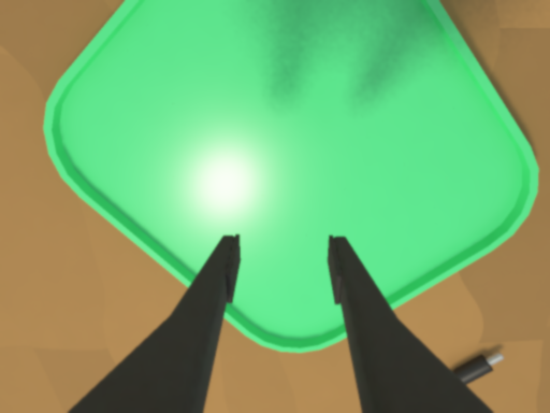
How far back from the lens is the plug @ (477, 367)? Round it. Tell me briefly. The depth of the plug @ (477, 367) is 26 cm.
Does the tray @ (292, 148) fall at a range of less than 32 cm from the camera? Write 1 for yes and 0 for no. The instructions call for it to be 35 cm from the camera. 1
